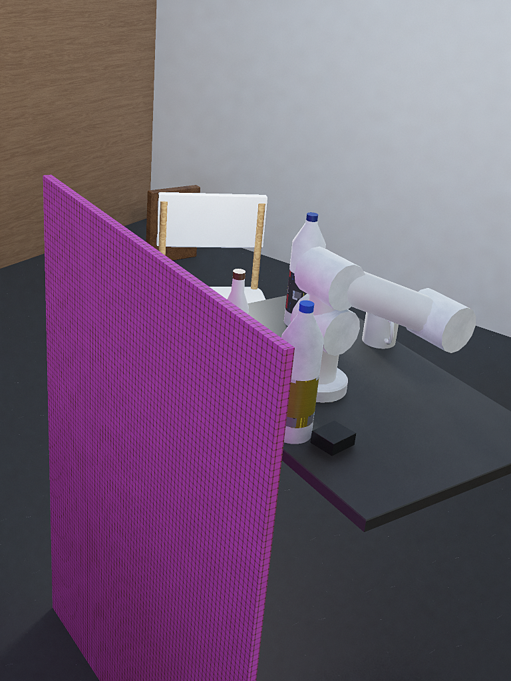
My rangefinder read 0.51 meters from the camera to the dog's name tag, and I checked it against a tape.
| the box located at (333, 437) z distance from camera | 1.92 meters. |
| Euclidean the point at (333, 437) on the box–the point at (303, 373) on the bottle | 0.16 meters. |
